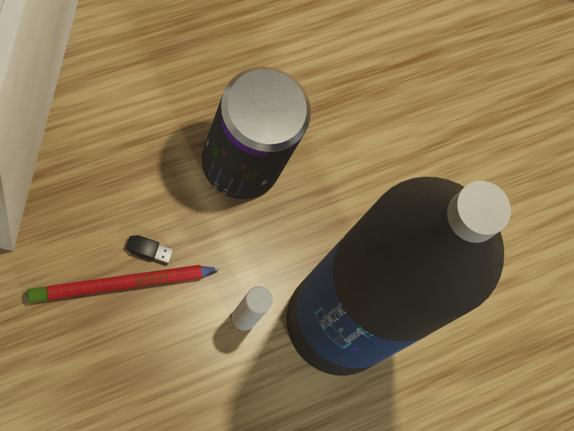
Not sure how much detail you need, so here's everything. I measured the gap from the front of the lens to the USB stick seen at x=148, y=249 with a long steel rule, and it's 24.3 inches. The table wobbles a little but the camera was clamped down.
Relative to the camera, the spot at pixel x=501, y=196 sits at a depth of 16.5 inches.
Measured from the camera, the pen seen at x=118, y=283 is 23.8 inches away.
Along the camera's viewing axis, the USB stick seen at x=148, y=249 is 24.3 inches out.
